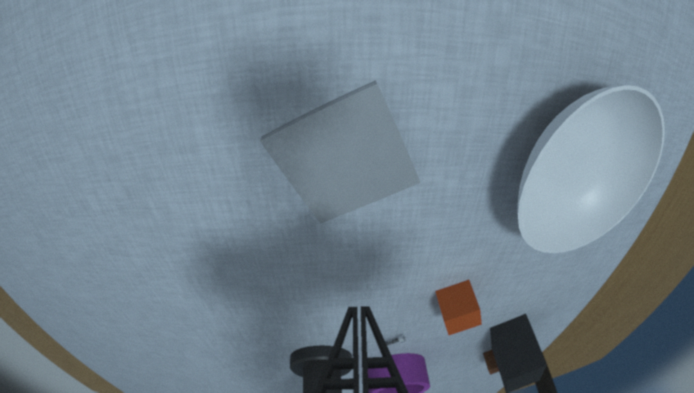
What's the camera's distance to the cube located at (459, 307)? around 301mm
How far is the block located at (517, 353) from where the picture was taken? around 360mm
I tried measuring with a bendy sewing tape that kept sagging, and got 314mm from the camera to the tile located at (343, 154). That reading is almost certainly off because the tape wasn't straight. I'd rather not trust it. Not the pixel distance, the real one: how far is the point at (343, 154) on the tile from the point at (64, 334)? around 649mm
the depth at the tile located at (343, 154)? around 208mm
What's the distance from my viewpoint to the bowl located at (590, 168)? around 232mm
